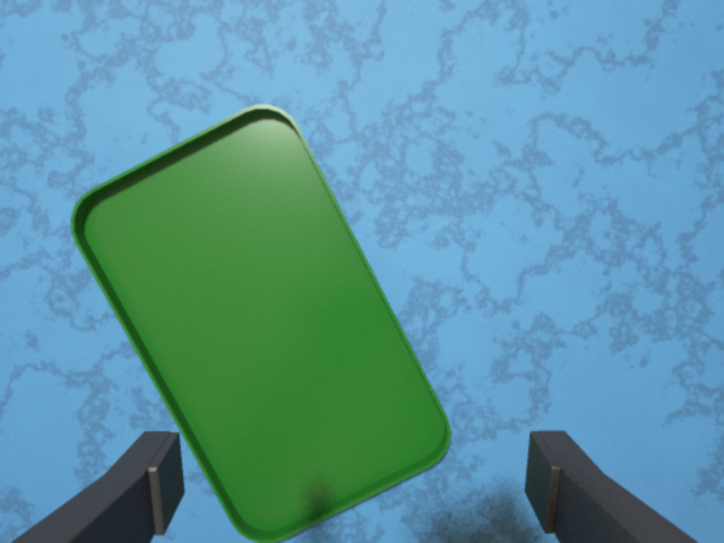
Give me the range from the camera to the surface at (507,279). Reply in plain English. Its depth is about 32.6 cm.
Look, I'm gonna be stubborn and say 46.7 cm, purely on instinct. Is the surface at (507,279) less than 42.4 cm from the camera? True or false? True
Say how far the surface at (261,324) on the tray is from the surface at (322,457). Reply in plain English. I get 9.6 cm.
